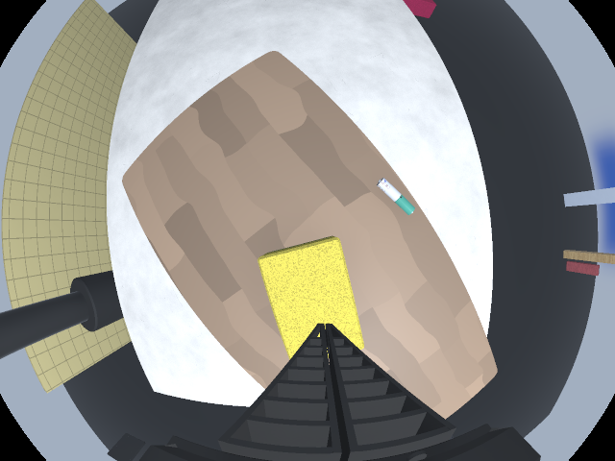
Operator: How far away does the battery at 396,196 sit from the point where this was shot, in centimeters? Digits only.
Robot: 19.3
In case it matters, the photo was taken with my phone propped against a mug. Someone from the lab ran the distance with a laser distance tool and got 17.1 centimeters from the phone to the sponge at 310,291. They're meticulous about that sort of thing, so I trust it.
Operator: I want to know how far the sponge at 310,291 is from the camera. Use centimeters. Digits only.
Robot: 17.1
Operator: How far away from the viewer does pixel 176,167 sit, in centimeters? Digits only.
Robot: 20.7
